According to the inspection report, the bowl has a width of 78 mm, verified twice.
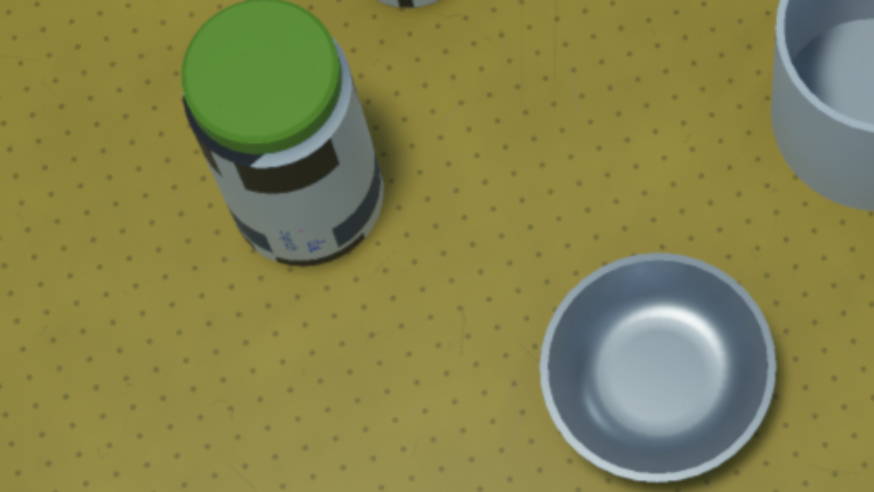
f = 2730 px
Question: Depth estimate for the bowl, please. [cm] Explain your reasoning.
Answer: Real size = 7.8 cm (as stated)
Edges: (553, 419), (761, 315)
Size in pixels = √((761 − 553)² + (419 − 315)²) = 233 px
Depth = focal length × real size / size in pixels = 2730 × 7.8 / 233 = 91.4 cm
